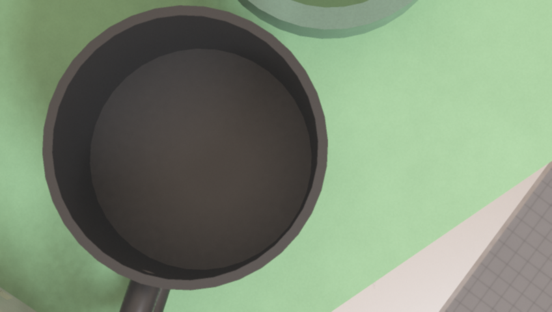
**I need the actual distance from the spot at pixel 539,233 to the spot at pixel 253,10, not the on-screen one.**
They're about 71.3 cm apart.

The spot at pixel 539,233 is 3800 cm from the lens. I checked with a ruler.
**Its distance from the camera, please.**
It looks closer to 113 cm, so I'd double-check that 3800 cm.

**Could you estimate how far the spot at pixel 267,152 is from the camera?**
Around 47.3 cm.

